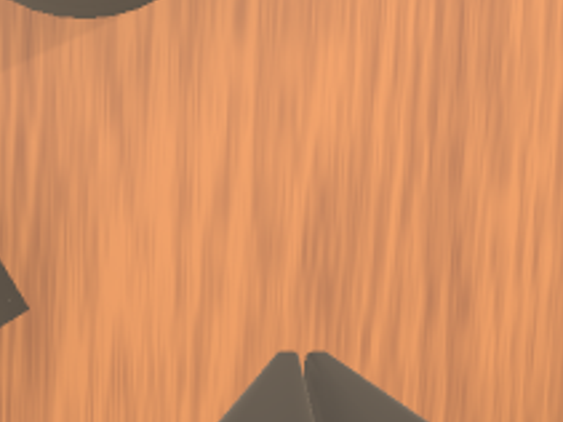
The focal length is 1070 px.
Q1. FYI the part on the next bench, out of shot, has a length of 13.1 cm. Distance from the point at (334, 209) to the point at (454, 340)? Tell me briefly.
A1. Close to 5.1 cm.

